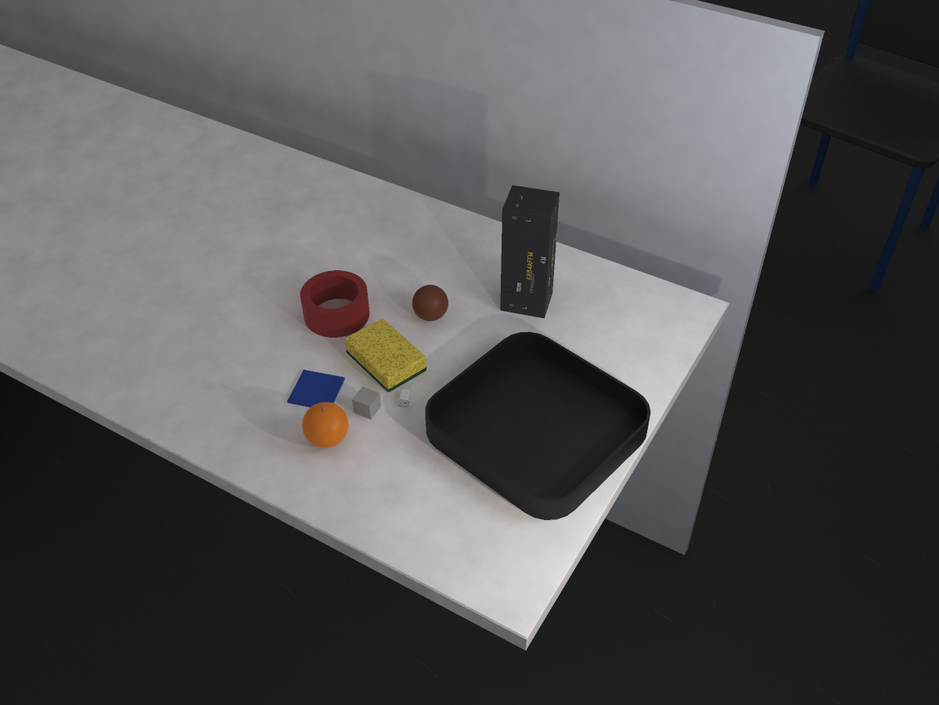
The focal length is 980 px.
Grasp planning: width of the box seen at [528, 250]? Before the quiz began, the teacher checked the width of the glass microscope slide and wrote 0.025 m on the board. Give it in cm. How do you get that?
Depth ≈ 147.1 cm
Opposite edges: (502, 249), (555, 253)
Size in the image = √((555 - 502)² + (253 - 249)²) = 53 px
Real size = depth · size in the image / focal length = 147.1 · 53 / 980 = 8.0 cm
